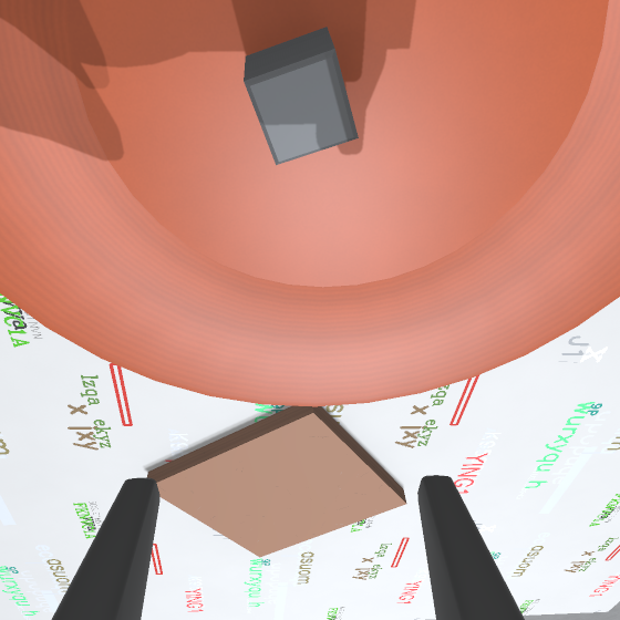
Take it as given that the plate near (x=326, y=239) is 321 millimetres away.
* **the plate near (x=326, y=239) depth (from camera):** 321 millimetres
